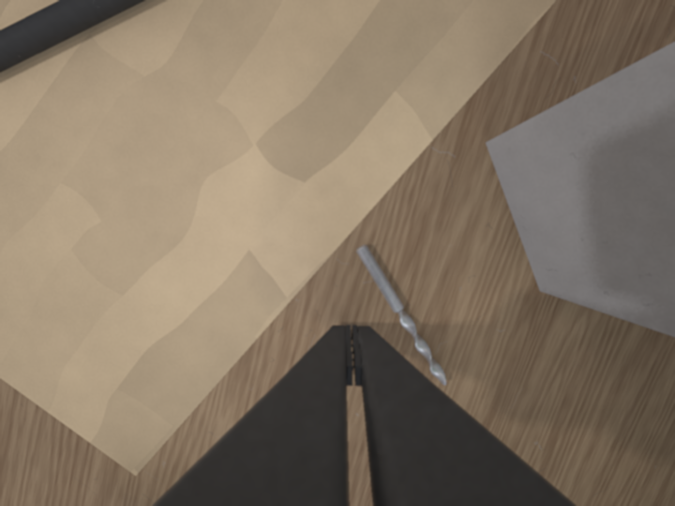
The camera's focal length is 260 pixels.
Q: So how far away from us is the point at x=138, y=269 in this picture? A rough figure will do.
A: 0.12 m
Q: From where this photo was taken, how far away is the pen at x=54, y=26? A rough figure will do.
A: 0.1 m
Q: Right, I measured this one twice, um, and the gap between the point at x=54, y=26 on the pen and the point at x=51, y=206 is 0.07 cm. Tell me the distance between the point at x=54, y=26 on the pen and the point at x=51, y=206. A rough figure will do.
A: Roughly 0.07 m. The 0.07 cm figure must have the wrong number or unit.
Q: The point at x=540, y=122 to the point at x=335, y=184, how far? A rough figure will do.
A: 0.08 m
